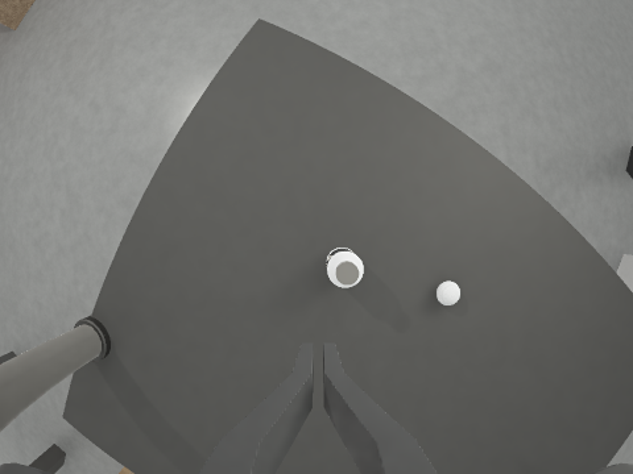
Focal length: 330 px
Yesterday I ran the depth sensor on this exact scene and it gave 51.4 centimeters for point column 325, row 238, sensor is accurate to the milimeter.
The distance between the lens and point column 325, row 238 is 51.4 centimeters.
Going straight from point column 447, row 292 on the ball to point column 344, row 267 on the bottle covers 19 centimeters.
